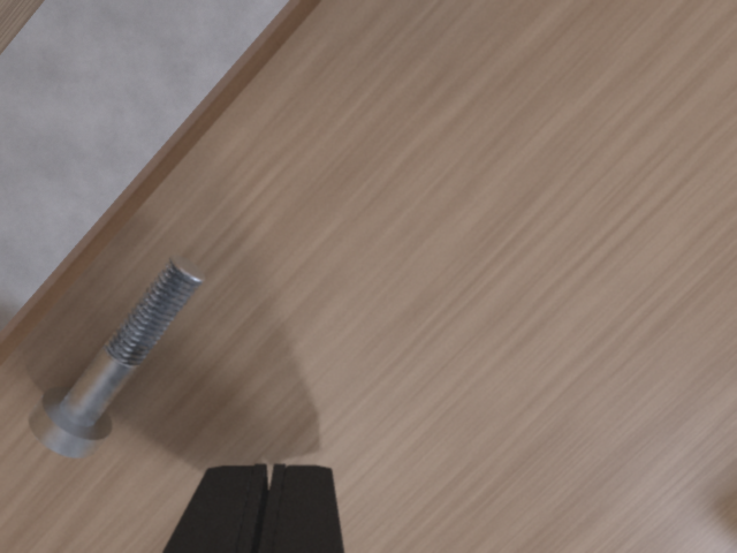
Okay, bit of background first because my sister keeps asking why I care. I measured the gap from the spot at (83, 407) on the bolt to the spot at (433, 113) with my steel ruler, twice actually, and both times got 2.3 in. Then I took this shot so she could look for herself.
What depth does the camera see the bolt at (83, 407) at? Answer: 3.3 in
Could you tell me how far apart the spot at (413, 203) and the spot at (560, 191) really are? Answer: 0.8 in
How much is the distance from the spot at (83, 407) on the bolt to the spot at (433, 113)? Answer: 2.3 in
